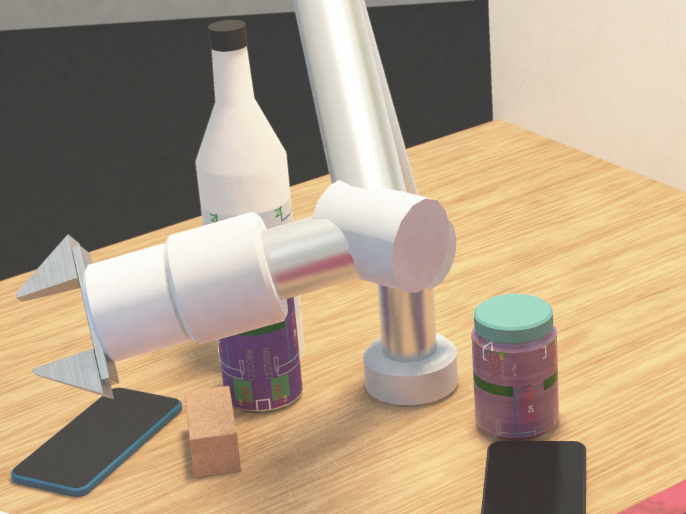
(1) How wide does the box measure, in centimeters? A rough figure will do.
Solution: Around 4 centimetres, I'd say.
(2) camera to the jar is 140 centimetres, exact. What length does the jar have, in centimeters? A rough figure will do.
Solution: It's 12 centimetres long.
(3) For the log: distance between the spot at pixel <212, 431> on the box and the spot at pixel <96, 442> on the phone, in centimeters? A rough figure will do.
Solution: It comes to 12 centimetres.
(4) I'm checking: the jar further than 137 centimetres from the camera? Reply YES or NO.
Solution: YES
